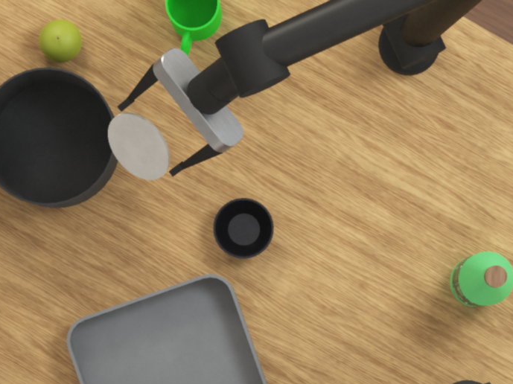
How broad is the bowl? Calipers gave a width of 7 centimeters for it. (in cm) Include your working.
Real size = 7.0 cm (from the question)
No estimate is needed, so the answer is 7.0 cm.
